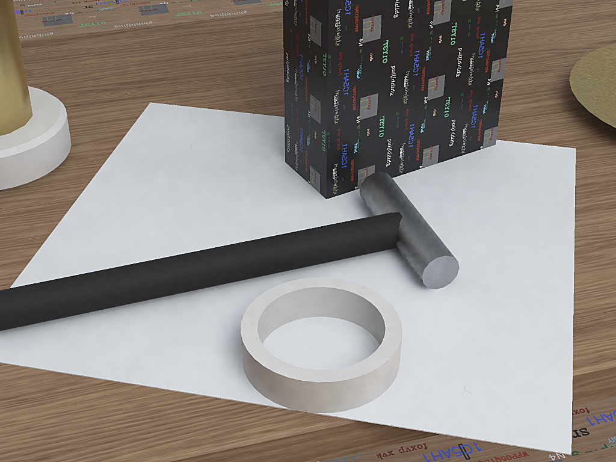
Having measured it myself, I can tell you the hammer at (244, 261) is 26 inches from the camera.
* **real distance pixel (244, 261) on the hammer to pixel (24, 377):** 6.1 inches.
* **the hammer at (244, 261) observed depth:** 26 inches.
